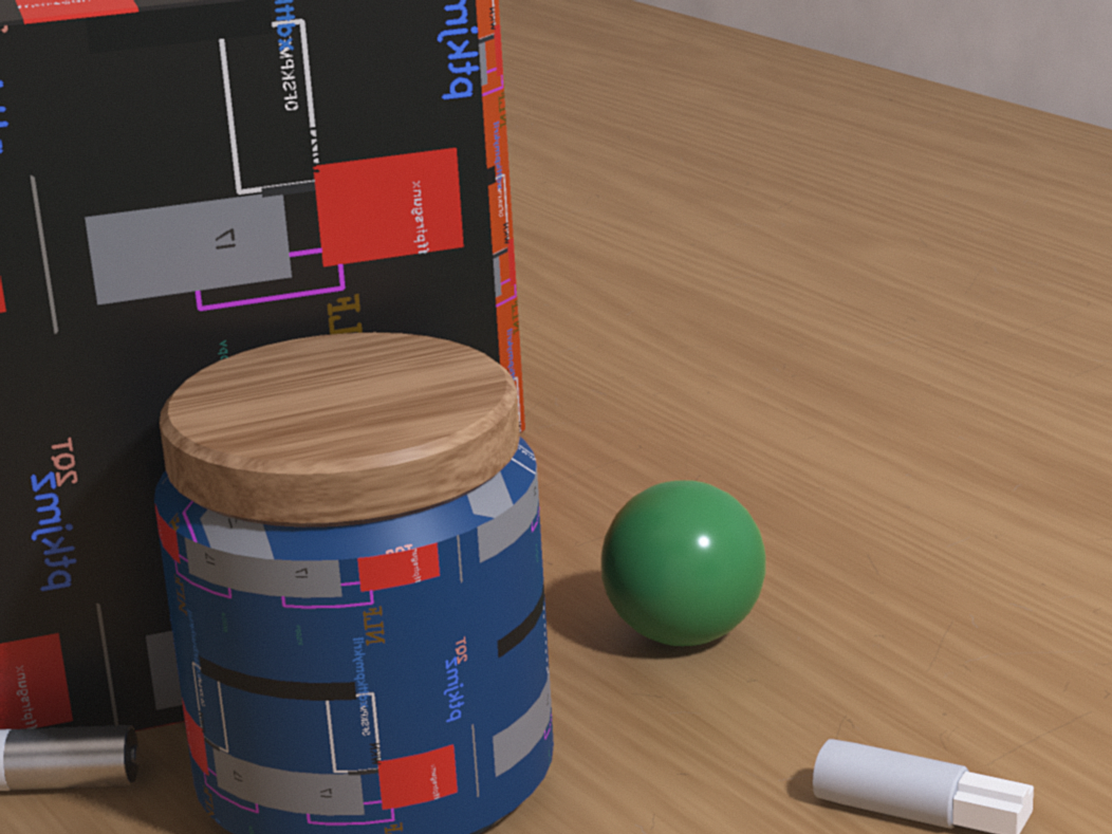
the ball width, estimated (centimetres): 4.2
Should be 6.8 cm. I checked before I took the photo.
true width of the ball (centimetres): 6.8
